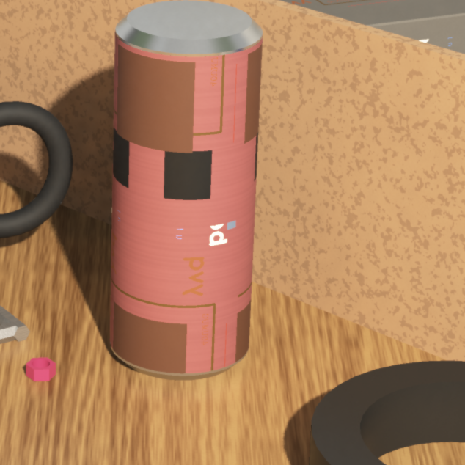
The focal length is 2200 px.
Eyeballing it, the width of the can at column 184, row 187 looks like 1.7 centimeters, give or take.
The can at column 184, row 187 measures 5.2 centimeters across.
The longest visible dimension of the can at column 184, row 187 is 14 centimeters.
